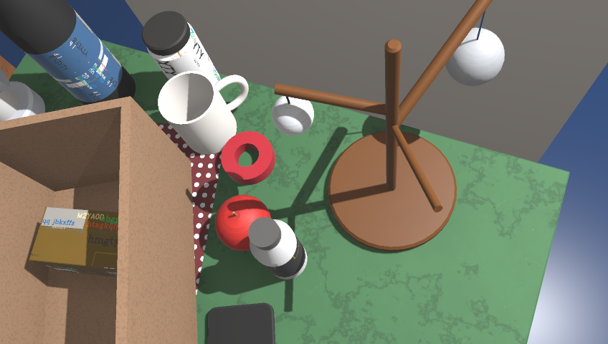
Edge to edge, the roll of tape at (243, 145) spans 6.6 centimetres.
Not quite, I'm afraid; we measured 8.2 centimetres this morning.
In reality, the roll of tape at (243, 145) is 8.2 centimetres wide.
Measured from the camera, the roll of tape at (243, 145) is 80.6 centimetres away.
